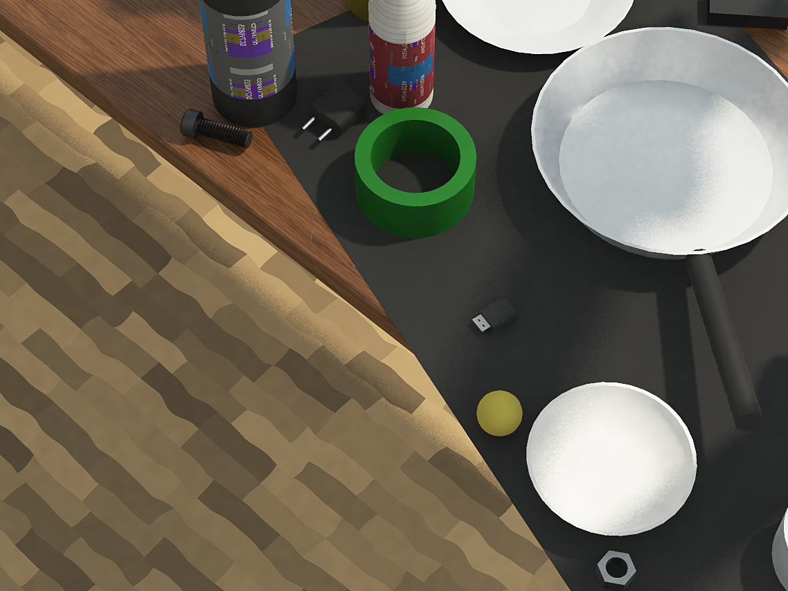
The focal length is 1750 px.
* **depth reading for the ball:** 4.5 ft.
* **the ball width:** 0.1 ft.
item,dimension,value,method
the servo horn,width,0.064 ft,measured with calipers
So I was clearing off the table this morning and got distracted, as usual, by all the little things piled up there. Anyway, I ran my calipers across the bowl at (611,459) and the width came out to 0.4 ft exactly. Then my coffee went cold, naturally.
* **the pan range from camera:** 4.7 ft.
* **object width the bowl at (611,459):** 0.4 ft.
